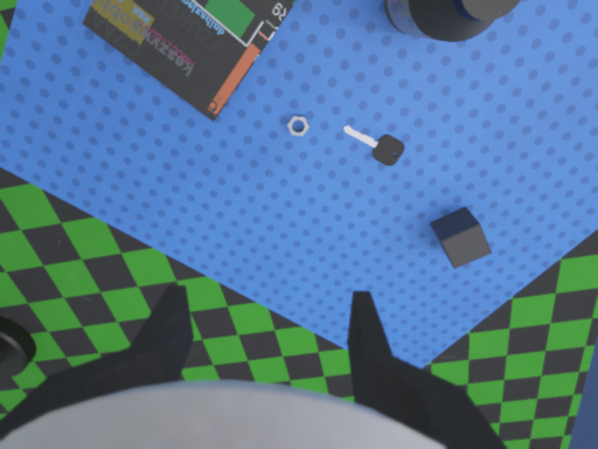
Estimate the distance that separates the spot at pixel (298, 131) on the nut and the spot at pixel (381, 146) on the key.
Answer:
From the spot at pixel (298, 131) on the nut to the spot at pixel (381, 146) on the key it is 7 centimeters.
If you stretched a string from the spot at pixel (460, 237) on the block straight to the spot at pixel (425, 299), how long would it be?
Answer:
Taking depth into account, the spot at pixel (460, 237) on the block and the spot at pixel (425, 299) are 11 centimeters apart.
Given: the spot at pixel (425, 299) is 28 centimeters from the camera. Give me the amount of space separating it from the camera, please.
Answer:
The camera sees the spot at pixel (425, 299) at a depth of 28 centimeters.
